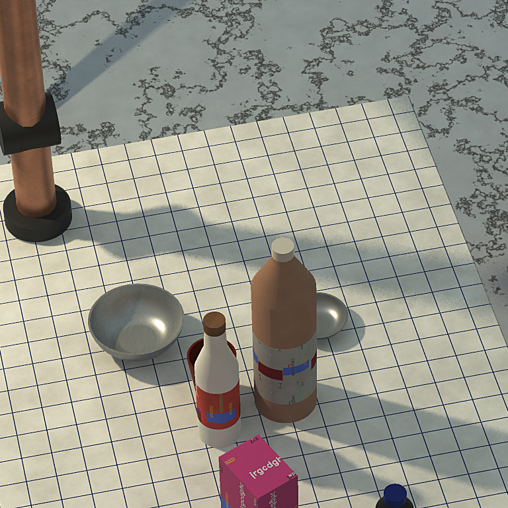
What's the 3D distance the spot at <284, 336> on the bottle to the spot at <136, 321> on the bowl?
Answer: 0.34 m
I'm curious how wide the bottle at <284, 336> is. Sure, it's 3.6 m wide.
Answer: It looks closer to 0.09 m, so I'd double-check that 3.6 m.
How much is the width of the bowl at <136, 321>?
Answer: 0.14 m
